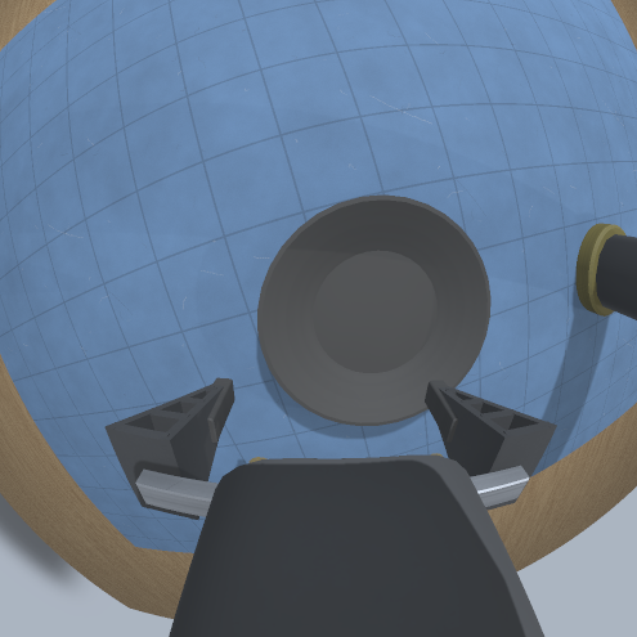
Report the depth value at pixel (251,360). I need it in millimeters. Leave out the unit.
214
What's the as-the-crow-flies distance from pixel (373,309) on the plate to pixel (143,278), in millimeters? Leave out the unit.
167
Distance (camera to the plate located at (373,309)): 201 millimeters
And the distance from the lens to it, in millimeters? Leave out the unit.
201
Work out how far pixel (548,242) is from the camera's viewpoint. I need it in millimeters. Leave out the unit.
194
